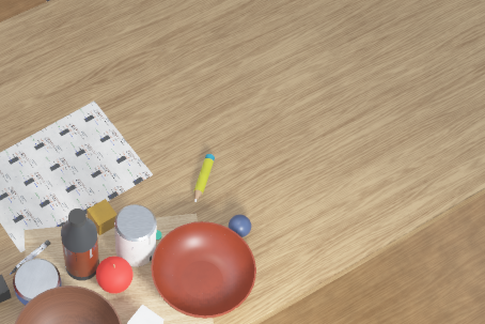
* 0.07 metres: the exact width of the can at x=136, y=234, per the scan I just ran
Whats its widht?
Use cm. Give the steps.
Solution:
Actual size = 7.0 cm (from the question)
No estimate is needed, so the answer is 7.0 cm.
